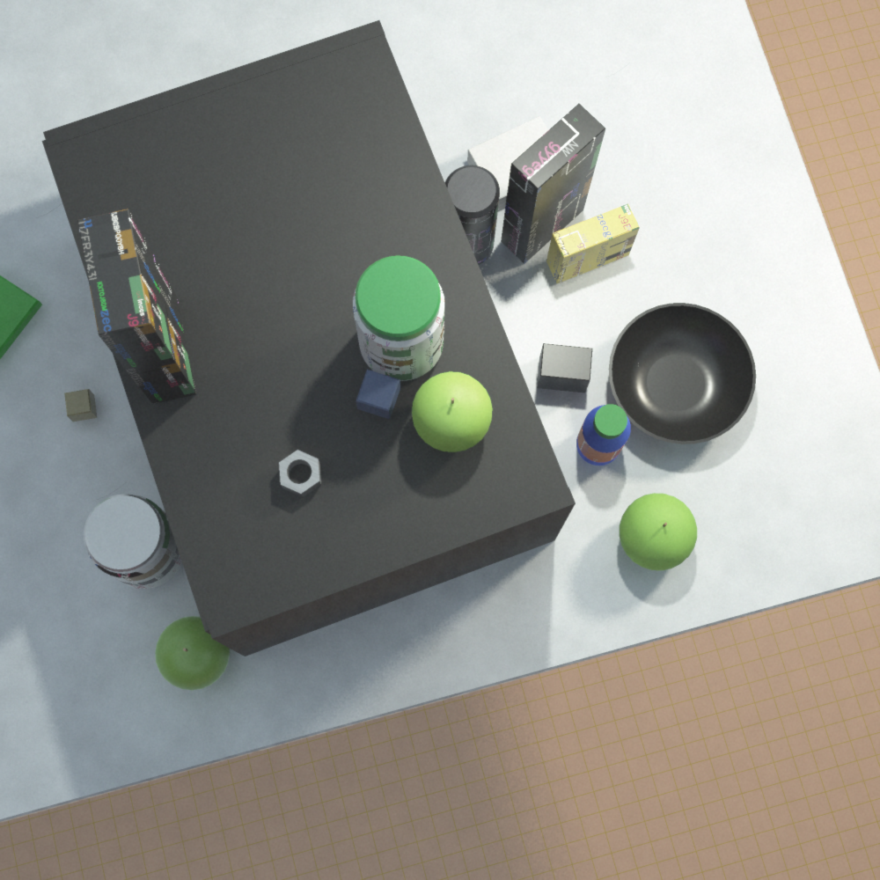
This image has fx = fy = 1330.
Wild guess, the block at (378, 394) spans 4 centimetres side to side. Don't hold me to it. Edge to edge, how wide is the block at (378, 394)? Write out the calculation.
Depth ~ 110.1 cm
Endpoints: (360, 388), (396, 400)
Apparent span = sqrt((396 - 360)**2 + (400 - 388)**2) = 38 px
Real span = depth * apparent span / focal length = 110.1 * 38 / 1330 = 3.1 cm
